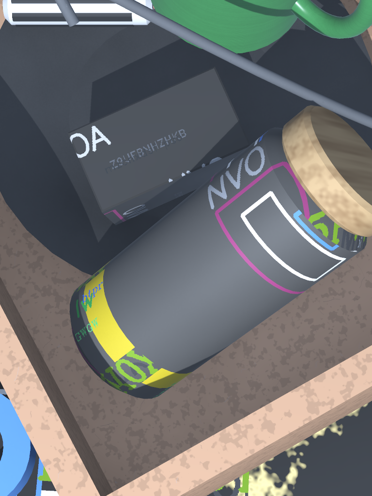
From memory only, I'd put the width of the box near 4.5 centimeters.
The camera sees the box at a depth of 49 centimeters.
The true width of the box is 7.4 centimeters.
